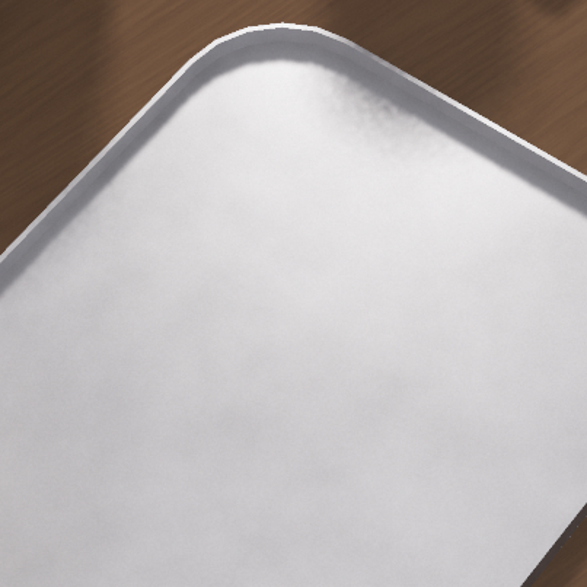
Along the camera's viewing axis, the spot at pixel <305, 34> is 41.7 inches out.
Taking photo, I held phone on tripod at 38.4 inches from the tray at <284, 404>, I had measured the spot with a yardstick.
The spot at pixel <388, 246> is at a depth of 39.8 inches.
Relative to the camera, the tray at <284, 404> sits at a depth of 38.4 inches.
